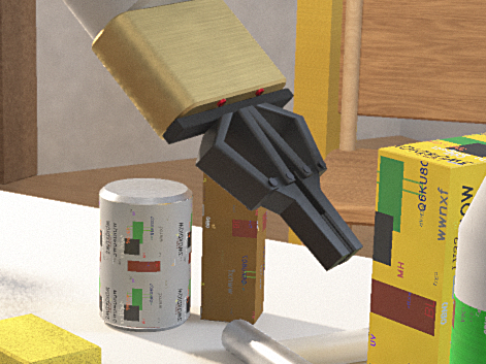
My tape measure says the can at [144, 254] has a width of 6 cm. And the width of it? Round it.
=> 6 cm.
